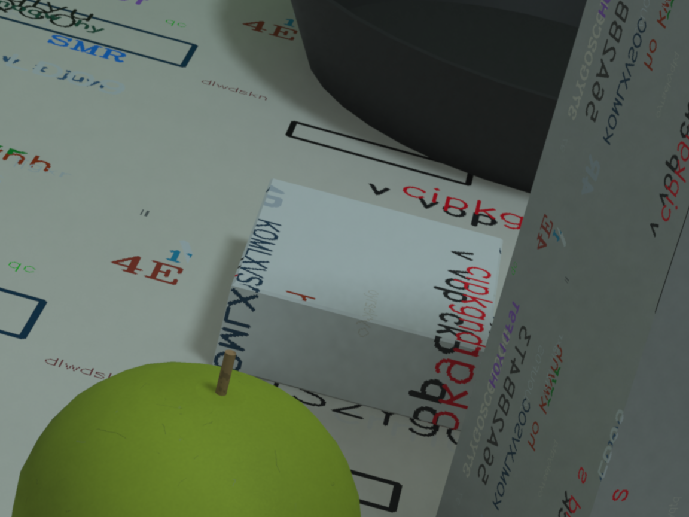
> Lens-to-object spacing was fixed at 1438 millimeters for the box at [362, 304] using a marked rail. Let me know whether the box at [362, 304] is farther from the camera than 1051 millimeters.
Yes.
